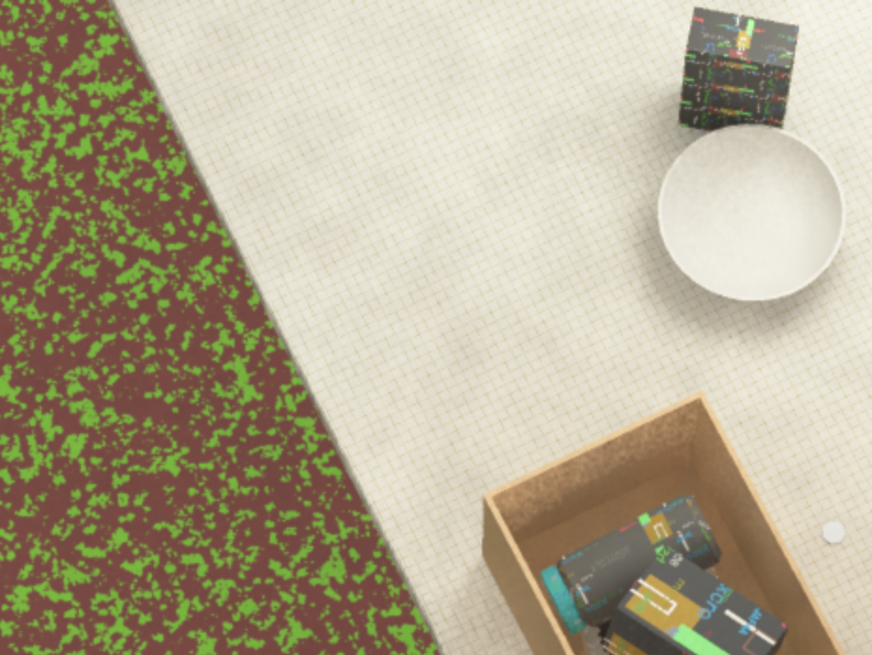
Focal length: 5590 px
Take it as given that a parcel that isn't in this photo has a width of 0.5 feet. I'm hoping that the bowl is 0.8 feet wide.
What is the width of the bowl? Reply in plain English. Width-wise, the bowl comes in at 0.5 feet.
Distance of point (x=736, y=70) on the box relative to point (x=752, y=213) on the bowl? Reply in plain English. Straight-line distance, point (x=752, y=213) on the bowl to point (x=736, y=70) on the box: 0.5 feet.
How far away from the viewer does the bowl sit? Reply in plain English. The distance between the lens and the bowl is 15.7 feet.
